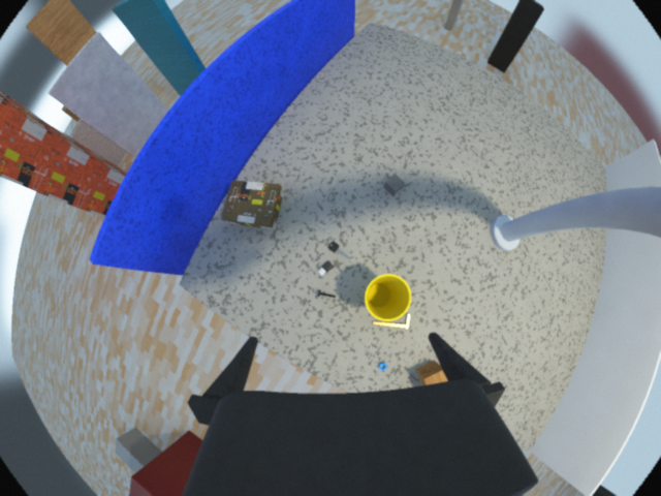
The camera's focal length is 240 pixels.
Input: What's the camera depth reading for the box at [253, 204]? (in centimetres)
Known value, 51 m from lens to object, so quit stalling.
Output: 51 m can't be right. It looks like about 51 cm.
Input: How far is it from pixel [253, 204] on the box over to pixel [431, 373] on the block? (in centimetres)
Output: Roughly 52 cm.
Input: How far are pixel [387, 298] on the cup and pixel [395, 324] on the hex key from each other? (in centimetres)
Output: Roughly 6 cm.
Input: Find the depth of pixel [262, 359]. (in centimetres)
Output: Roughly 113 cm.
